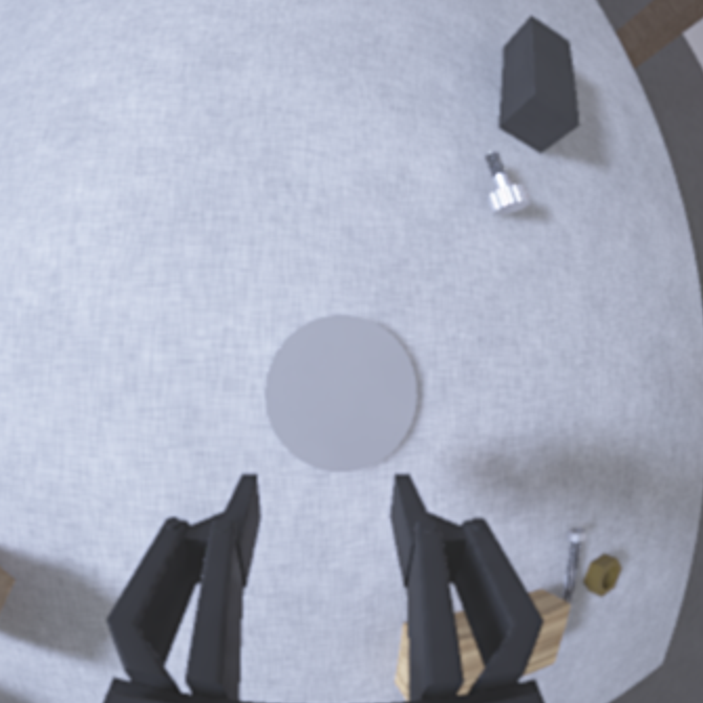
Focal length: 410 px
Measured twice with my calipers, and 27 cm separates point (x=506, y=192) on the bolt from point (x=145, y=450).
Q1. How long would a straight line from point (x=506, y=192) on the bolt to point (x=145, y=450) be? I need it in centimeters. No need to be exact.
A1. 27 cm

